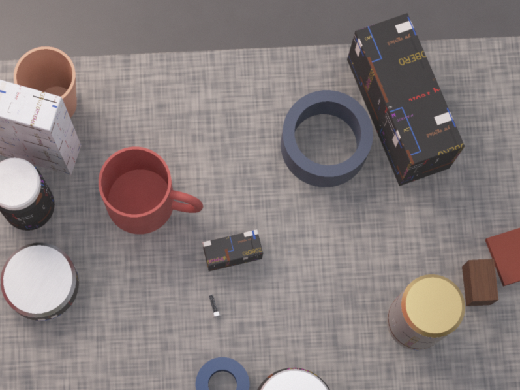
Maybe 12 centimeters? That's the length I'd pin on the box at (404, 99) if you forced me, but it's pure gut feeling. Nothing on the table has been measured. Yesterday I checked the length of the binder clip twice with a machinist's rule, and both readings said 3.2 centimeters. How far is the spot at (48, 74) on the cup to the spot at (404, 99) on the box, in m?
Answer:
0.41
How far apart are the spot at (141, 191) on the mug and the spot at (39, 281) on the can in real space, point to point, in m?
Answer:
0.16
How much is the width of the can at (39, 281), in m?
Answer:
0.09
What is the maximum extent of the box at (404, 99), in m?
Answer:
0.18
